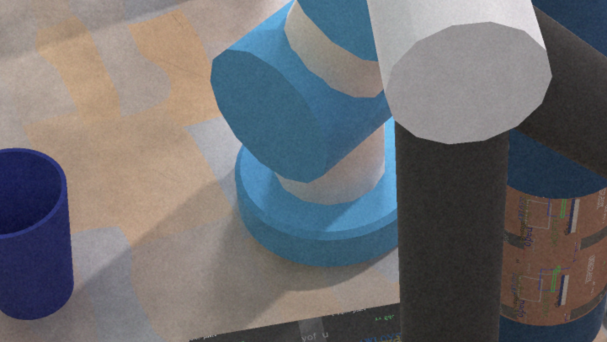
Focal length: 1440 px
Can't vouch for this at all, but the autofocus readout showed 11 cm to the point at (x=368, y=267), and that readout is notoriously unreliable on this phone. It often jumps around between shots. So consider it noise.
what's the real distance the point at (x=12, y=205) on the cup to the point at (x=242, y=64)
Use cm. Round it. 18
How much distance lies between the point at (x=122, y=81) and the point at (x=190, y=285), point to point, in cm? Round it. 20
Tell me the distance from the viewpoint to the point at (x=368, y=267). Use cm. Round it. 94
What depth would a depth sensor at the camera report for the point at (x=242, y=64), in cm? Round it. 86
